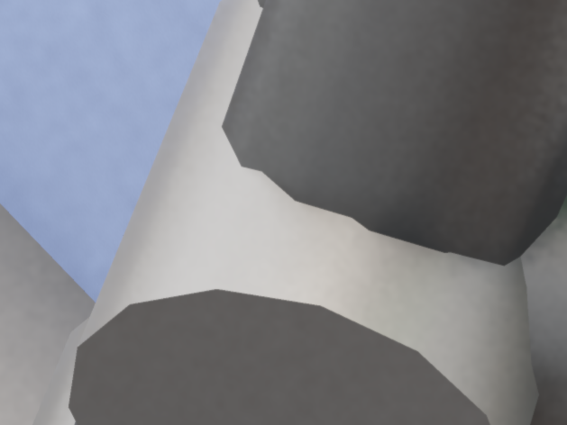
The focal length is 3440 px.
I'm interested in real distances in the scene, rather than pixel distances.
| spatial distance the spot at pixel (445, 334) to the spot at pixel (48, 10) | 362 millimetres |
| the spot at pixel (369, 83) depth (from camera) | 419 millimetres |
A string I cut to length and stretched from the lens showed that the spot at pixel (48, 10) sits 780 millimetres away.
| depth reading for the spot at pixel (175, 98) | 741 millimetres |
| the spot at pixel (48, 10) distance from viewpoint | 780 millimetres |
